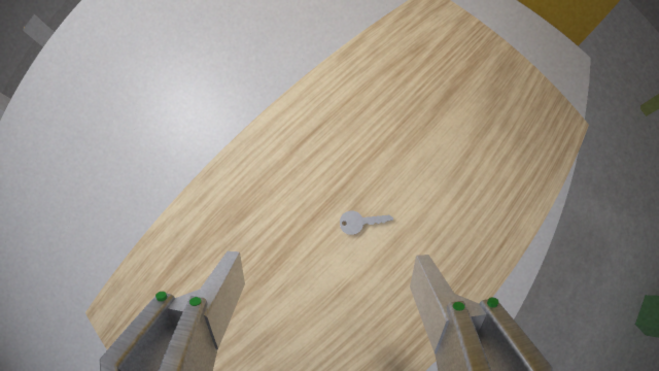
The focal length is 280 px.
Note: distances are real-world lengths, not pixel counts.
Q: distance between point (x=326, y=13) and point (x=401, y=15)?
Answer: About 8.6 centimetres
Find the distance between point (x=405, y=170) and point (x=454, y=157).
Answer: About 5 centimetres
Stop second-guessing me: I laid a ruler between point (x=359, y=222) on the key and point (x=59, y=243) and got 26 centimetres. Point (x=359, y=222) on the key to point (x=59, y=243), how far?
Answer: 26 centimetres
